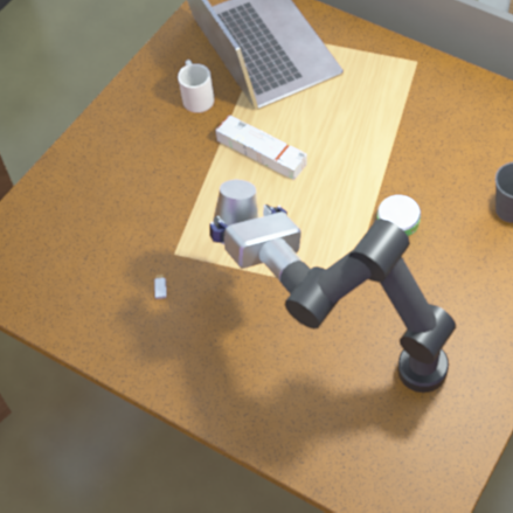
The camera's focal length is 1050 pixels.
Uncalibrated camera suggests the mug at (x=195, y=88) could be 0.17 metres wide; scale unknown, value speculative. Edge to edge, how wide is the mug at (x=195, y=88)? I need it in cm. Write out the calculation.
Depth ~ 220.2 cm
Edges: (180, 88), (210, 83)
Apparent span = sqrt((210 - 180)**2 + (88 - 83)**2) = 30 px
Physical span = depth * apparent span / focal length = 220.2 * 30 / 1050 = 6.3 cm
